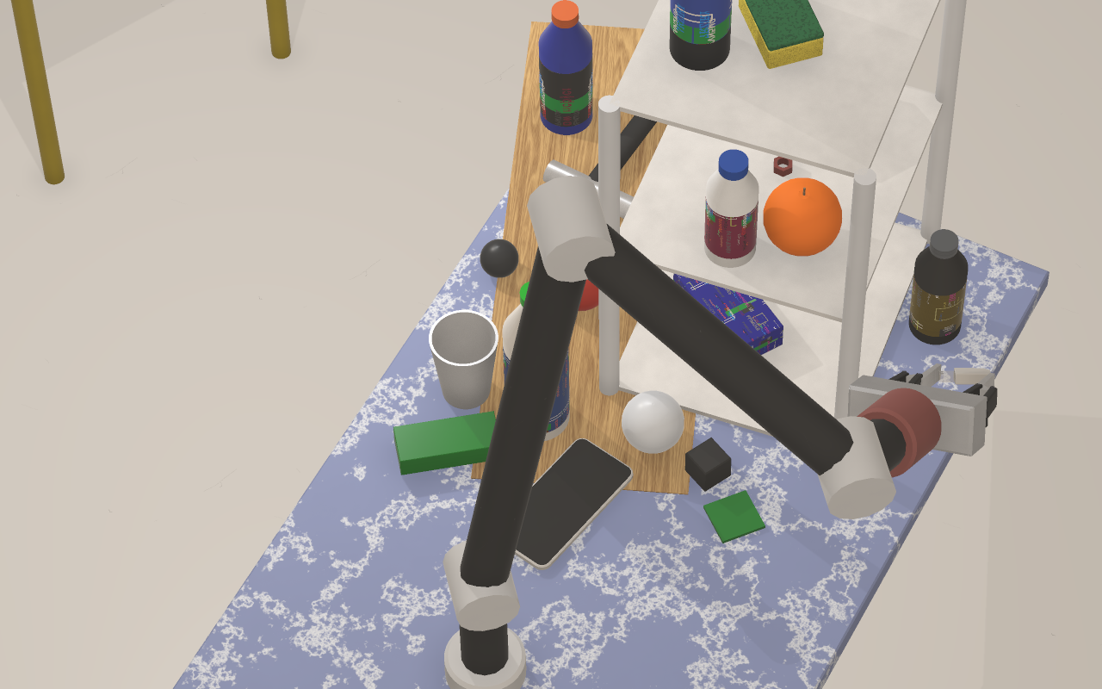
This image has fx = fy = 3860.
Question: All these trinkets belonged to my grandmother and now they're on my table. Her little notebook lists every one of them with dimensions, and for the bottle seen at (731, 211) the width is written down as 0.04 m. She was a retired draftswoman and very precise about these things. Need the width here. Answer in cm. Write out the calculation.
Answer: Real size = 4.0 cm (as stated)
No estimate is needed, so the answer is 4.0 cm.
